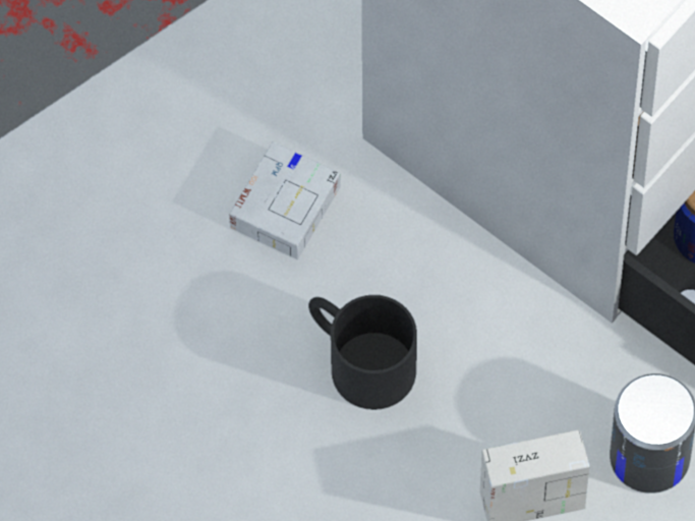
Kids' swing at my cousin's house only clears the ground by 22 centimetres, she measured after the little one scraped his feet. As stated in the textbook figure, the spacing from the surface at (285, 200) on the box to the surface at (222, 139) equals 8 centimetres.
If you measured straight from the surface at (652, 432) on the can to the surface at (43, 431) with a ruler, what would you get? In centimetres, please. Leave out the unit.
43
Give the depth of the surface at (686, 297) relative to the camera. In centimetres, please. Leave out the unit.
335
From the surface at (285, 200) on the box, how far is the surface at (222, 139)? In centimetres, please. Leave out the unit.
8
